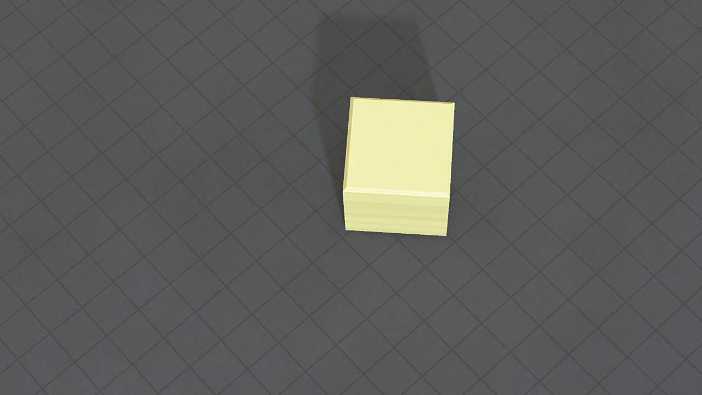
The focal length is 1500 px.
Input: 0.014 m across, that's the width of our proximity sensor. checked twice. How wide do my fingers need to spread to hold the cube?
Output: about 0.027 m
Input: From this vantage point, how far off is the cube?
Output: about 0.382 m
